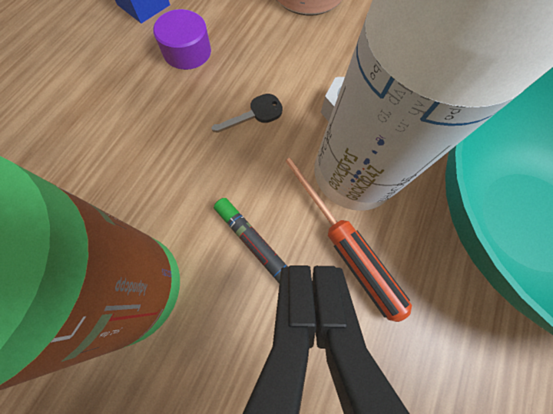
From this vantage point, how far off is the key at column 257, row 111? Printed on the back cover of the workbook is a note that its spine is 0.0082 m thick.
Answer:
0.191 m
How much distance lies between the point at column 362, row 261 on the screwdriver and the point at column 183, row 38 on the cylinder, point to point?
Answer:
0.191 m
